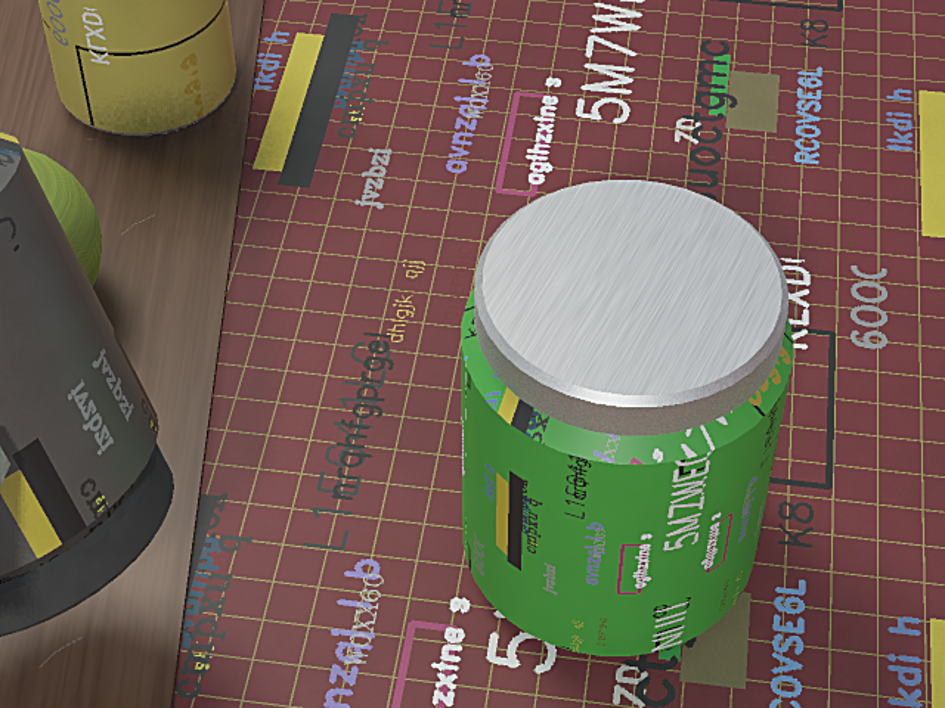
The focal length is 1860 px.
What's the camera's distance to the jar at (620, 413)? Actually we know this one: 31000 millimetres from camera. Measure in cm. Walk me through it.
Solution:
31000 millimetres can't be right, so I'll go by the picture.
Real size ≈ 8.4 cm
Edge pixels: (462, 418), (781, 418)
Apparent size = 781 - 462 = 319 px
Depth = focal length * real size / apparent size = 1860 * 8.4 / 319 = 49.0 cm
